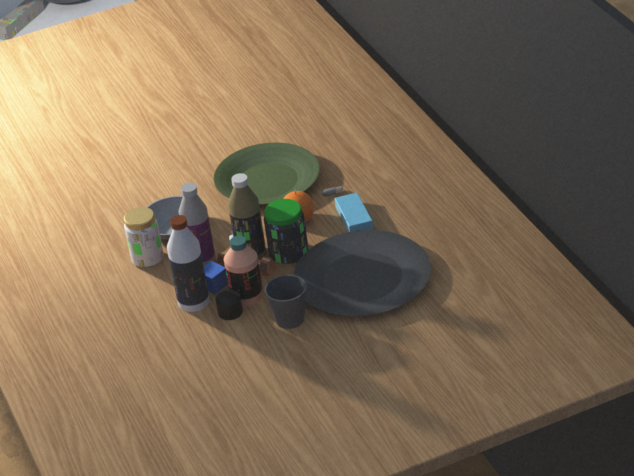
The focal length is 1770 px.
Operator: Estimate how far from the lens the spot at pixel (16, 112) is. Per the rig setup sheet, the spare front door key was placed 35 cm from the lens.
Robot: ~397 cm
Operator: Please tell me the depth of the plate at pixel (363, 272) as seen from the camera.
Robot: ~337 cm
